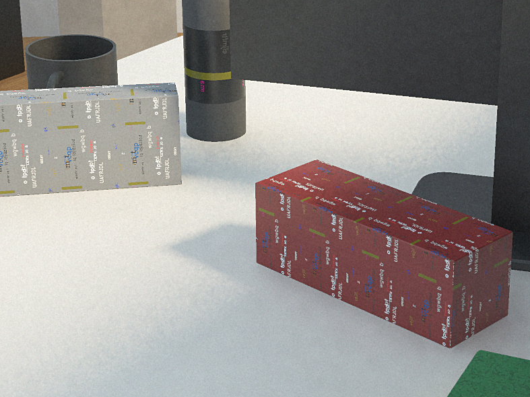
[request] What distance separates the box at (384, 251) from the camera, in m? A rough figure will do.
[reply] 1.04
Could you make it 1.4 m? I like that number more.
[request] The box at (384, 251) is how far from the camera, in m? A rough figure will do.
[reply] 1.04
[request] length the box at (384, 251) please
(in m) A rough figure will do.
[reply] 0.22
